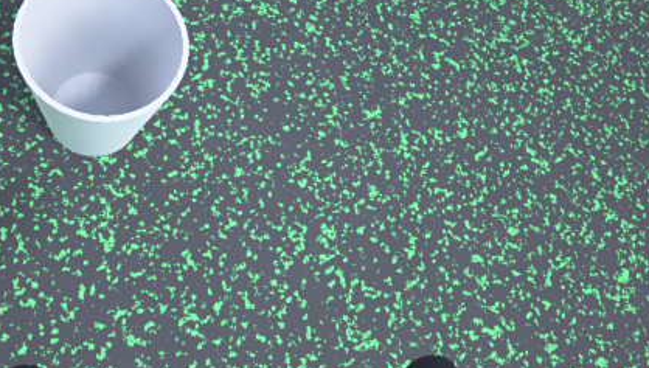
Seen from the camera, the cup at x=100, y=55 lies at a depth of 35.7 centimetres.
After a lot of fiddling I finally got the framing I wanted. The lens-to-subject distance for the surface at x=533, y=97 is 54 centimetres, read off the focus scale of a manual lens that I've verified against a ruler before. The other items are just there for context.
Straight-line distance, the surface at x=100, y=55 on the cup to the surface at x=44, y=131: 6.5 centimetres.
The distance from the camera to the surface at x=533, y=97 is 54 centimetres.
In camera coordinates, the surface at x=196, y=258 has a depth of 38.3 centimetres.
